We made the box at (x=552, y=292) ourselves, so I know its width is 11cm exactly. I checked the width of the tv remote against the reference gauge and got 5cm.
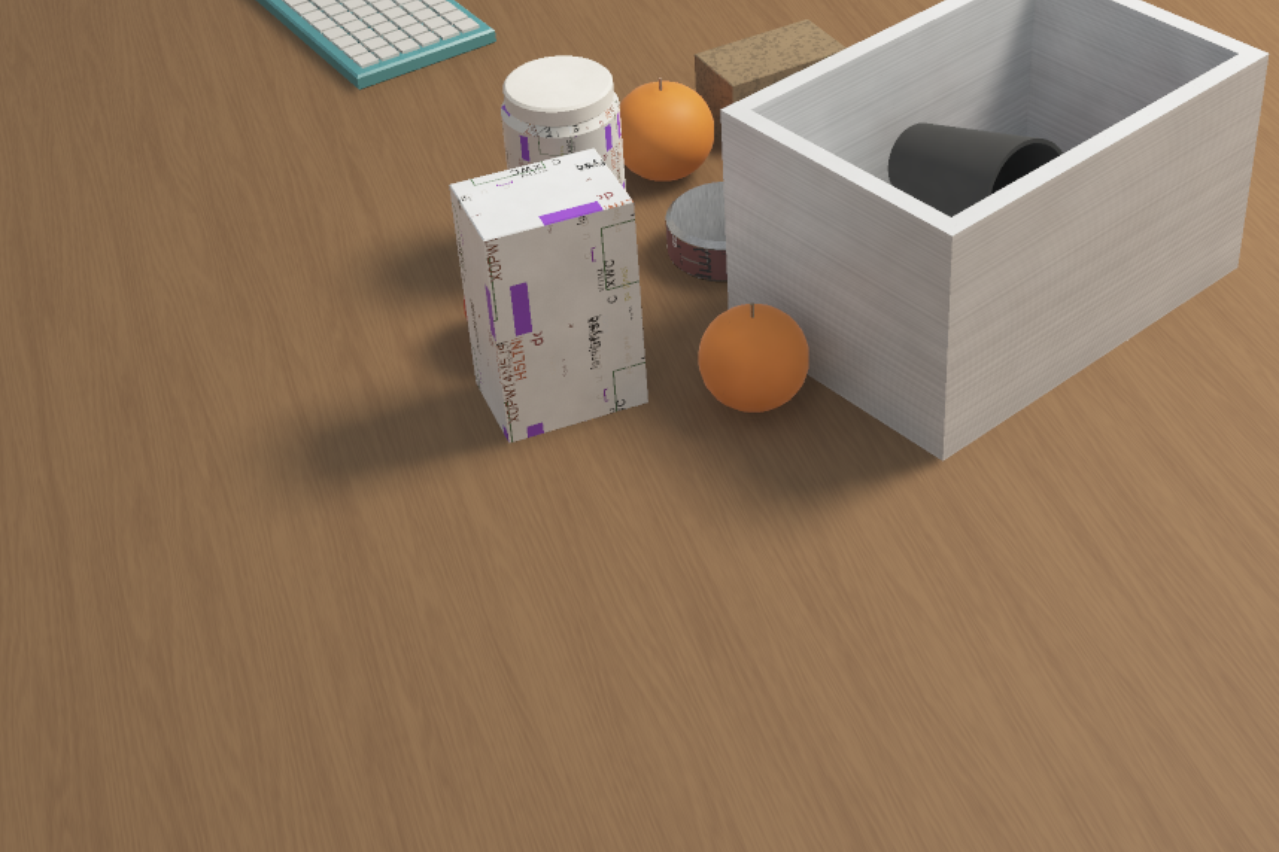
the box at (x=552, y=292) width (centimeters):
11
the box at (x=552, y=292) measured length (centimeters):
17
